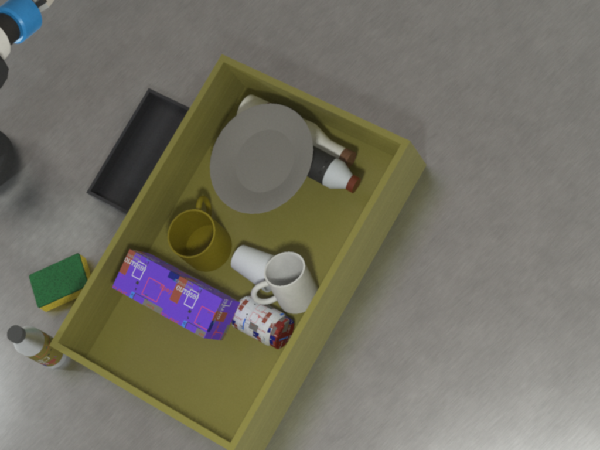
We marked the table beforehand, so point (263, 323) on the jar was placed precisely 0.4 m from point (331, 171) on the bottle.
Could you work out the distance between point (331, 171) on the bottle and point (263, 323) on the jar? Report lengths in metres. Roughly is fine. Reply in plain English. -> Straight line: 0.4 m.
